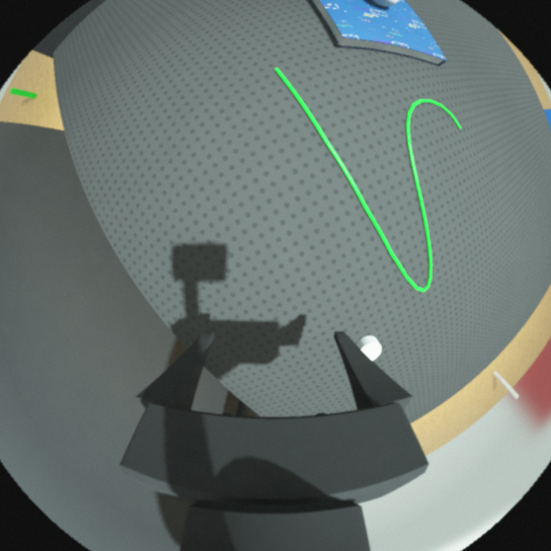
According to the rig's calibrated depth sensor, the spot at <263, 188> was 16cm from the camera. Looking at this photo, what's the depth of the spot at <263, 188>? 16cm.
